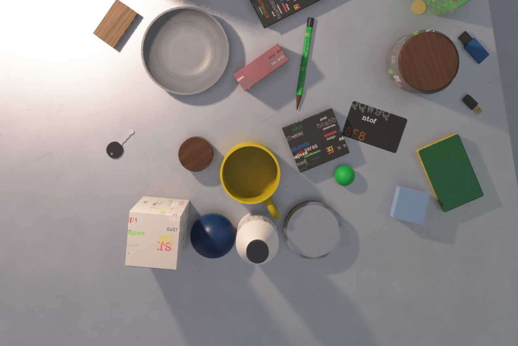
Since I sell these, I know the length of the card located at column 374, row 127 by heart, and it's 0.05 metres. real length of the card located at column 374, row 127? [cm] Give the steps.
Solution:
Physical span ~ 5.0 cm (as stated)
So the length is 5.0 cm.
